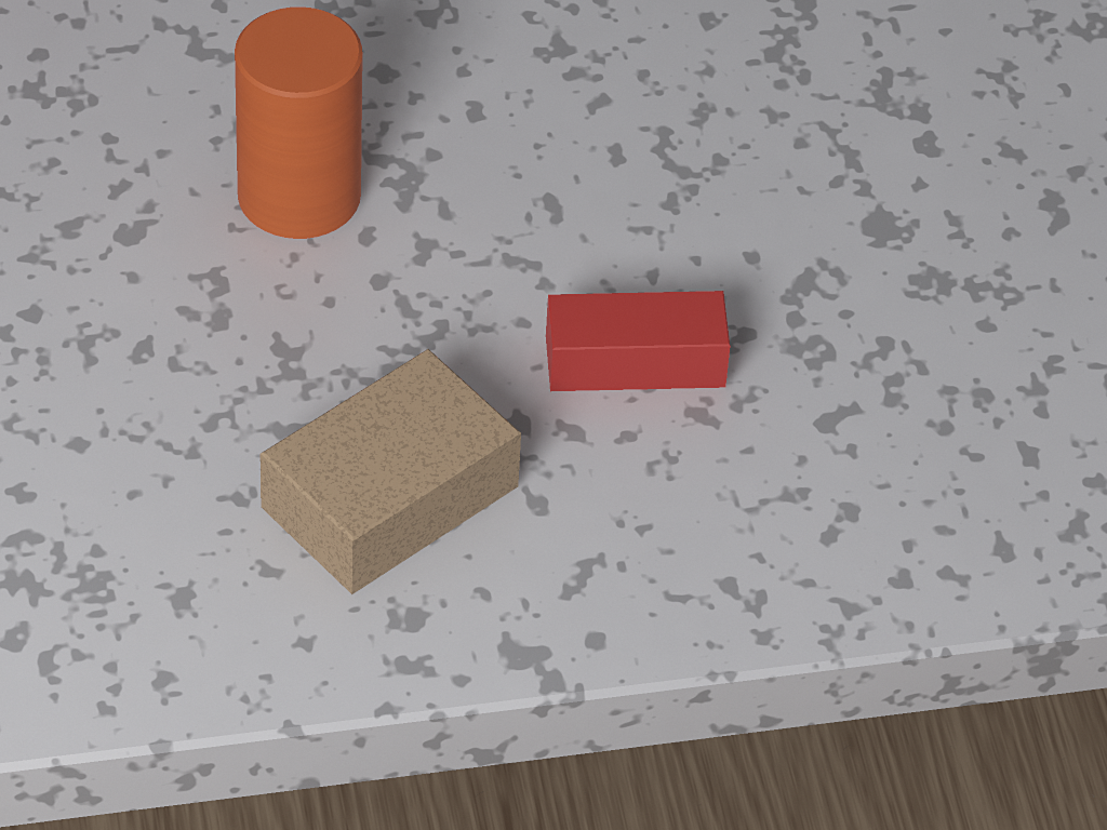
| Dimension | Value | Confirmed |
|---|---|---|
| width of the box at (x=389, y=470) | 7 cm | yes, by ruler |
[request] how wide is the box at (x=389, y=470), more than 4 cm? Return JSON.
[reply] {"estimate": true}
